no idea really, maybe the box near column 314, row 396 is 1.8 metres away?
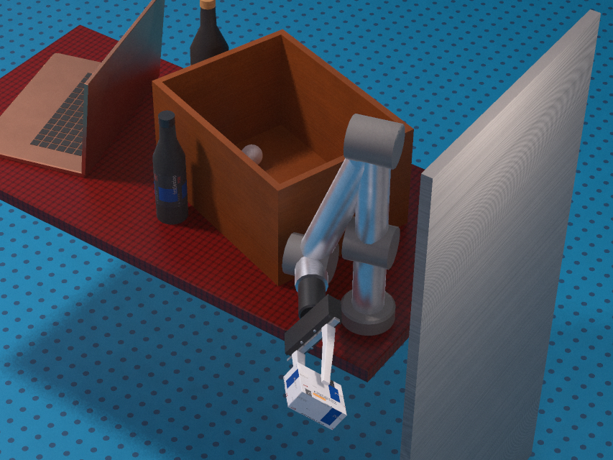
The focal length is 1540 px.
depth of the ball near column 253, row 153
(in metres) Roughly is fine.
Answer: Approx. 3 metres
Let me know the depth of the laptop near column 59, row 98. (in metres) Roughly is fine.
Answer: Approx. 3.2 metres
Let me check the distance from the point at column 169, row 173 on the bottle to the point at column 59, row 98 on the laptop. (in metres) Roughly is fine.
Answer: Approx. 0.5 metres
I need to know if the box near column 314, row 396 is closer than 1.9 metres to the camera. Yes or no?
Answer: No
